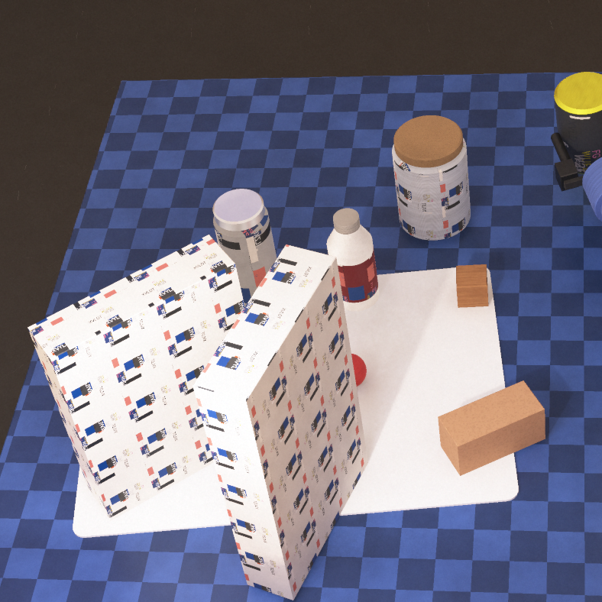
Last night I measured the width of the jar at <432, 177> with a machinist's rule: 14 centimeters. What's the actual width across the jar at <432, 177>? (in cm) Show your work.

Physical size ≈ 14.0 cm (your figure)
Answer: 14.0 cm
